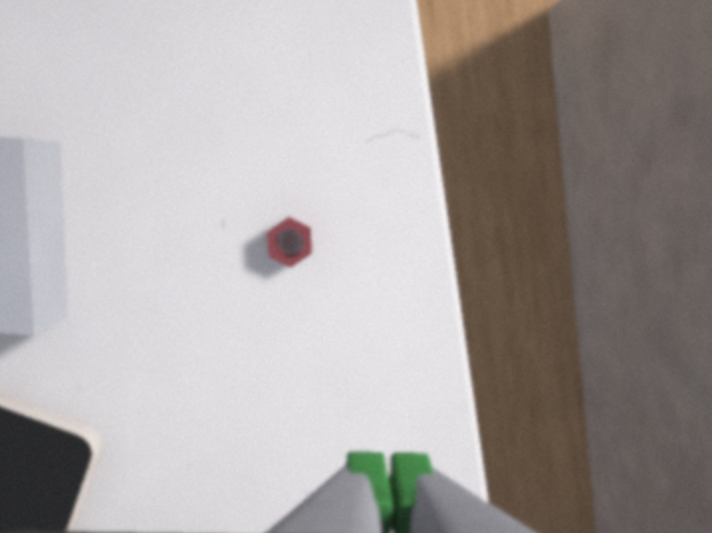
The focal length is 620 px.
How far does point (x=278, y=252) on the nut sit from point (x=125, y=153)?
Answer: around 6.7 cm
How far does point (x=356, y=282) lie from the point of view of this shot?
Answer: around 24.3 cm
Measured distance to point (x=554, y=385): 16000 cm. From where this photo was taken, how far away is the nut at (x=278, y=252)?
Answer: around 23.2 cm
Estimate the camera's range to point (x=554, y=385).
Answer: I think there's been a mix-up: it looks like 122.8 cm, not 16000 cm.
